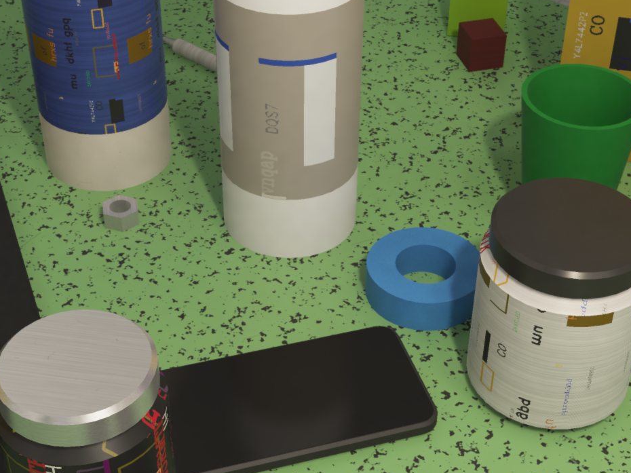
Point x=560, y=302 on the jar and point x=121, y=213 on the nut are 27.2 centimetres apart.
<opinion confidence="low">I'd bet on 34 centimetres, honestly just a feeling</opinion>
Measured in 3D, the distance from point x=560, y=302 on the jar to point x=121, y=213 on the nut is 27.2 centimetres.
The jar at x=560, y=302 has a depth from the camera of 52.3 centimetres.
